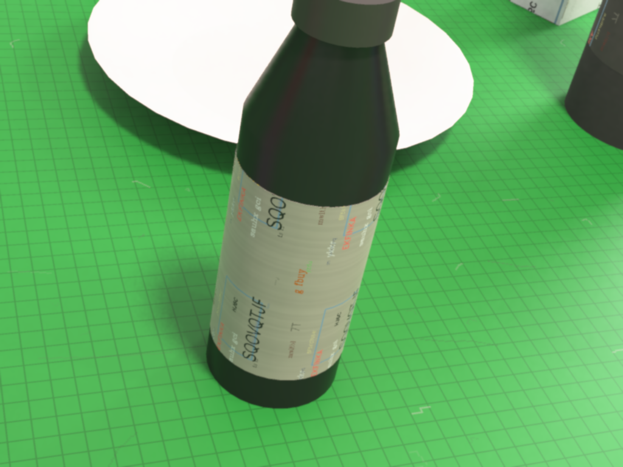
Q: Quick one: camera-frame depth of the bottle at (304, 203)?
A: 29.4 centimetres
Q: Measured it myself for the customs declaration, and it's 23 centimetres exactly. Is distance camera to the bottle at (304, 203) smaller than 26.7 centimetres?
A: yep
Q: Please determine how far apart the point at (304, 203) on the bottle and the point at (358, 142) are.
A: 1.9 centimetres
